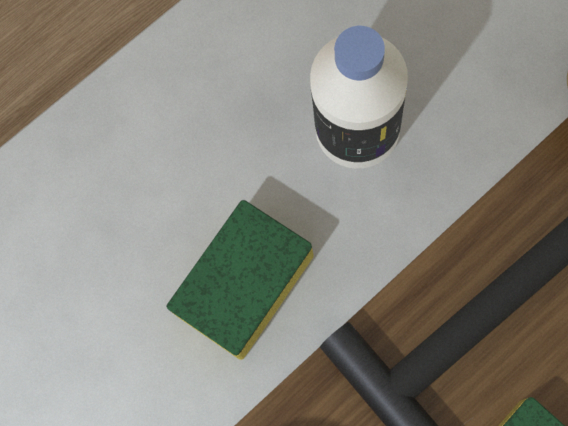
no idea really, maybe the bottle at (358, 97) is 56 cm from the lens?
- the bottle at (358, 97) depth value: 57.3 cm
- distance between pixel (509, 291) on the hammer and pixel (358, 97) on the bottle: 17.1 cm
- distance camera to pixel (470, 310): 62.3 cm
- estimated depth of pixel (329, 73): 57.6 cm
